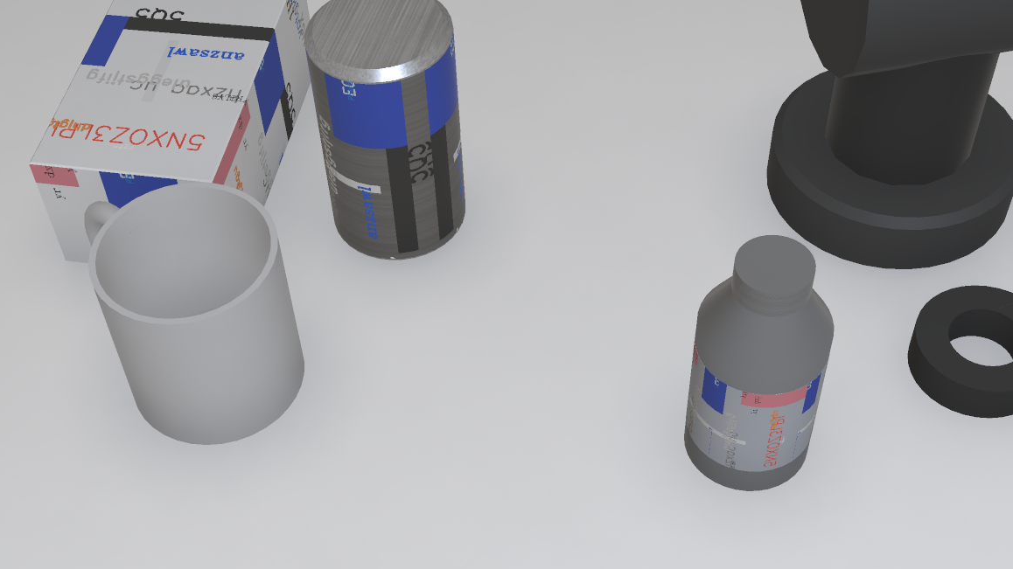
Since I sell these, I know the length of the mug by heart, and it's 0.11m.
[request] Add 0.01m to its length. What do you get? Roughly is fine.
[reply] 0.12m.
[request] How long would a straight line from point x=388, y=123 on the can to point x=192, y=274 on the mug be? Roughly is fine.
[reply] About 0.11m.
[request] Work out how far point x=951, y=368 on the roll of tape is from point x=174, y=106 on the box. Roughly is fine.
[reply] About 0.35m.
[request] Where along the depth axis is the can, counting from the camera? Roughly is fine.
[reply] About 0.63m.
